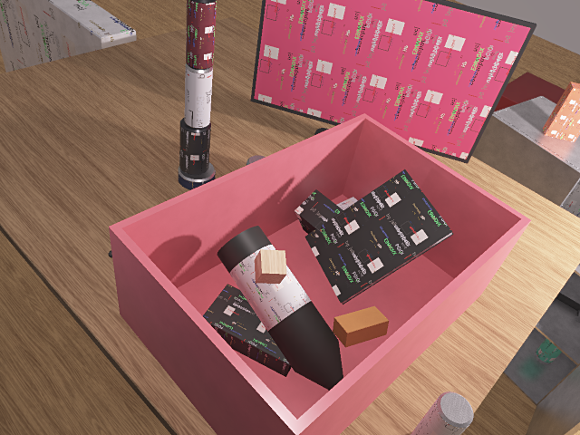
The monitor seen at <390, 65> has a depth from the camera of 116 cm.
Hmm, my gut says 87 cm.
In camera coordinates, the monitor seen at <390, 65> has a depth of 116 cm.
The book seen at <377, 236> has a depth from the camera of 94 cm.
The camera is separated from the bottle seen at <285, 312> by 80 cm.
